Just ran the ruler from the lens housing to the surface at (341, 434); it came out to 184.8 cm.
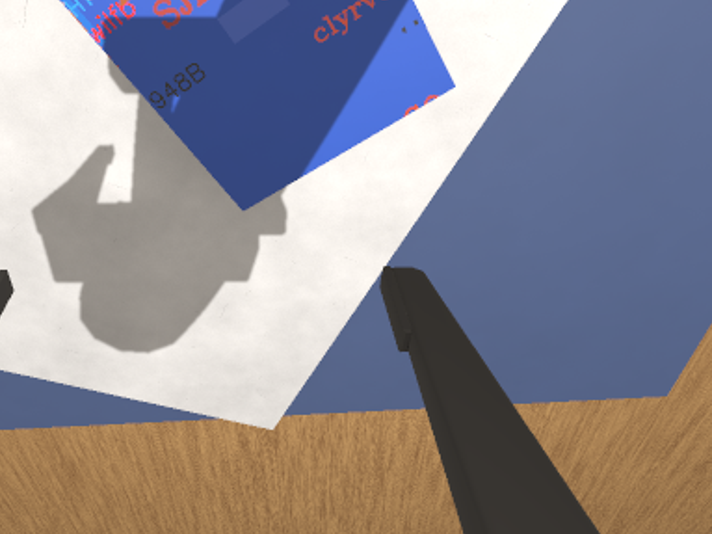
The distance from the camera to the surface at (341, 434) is 184.8 cm.
